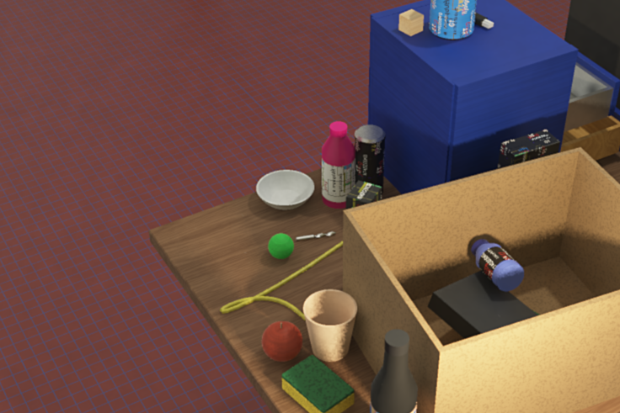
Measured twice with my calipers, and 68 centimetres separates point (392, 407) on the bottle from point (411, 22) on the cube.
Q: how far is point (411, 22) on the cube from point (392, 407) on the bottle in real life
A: 68 centimetres.
